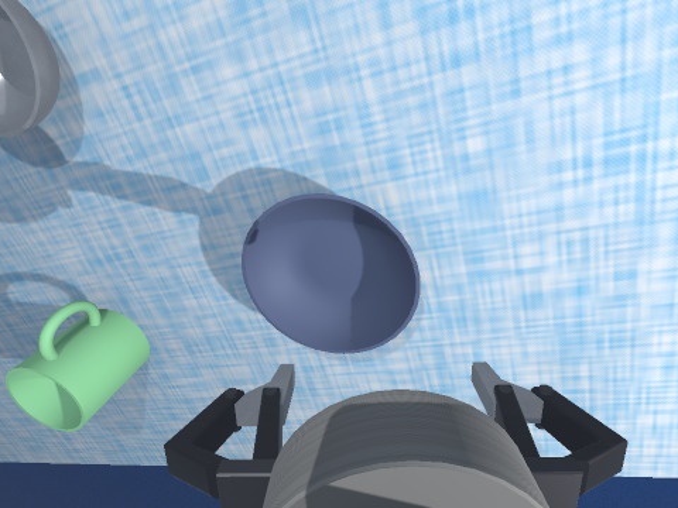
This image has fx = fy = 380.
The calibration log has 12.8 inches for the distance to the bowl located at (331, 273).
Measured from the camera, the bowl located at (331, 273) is 12.8 inches away.
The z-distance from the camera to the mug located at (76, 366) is 14.1 inches.
